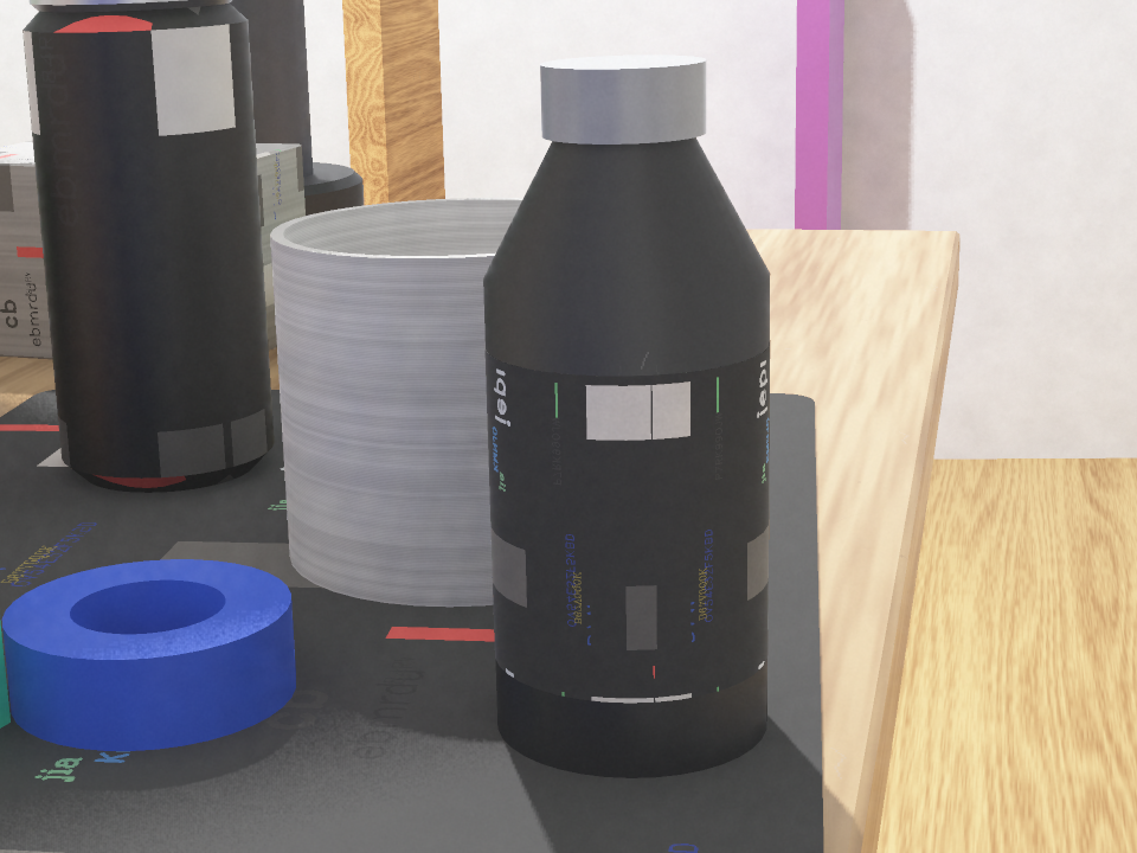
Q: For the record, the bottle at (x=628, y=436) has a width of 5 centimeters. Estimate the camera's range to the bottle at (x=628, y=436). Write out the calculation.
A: True size ≈ 5.0 cm (as stated)
Opposite edges: (487, 416), (769, 416)
Apparent size = 769 - 487 = 282 px
Focal length ≈ 1950 px
Depth = focal length · true size / apparent size = 1950 · 5.0 / 282 = 34.6 cm
